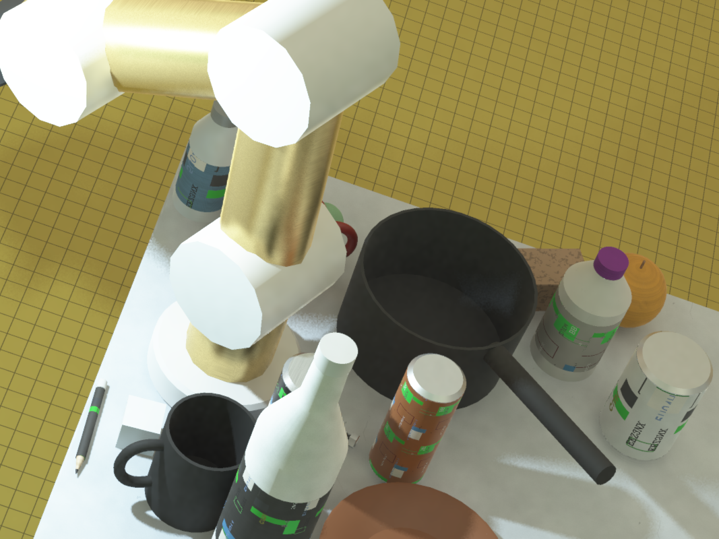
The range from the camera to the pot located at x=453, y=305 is 7.2 feet.
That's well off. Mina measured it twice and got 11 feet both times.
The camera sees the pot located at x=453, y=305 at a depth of 11 feet.
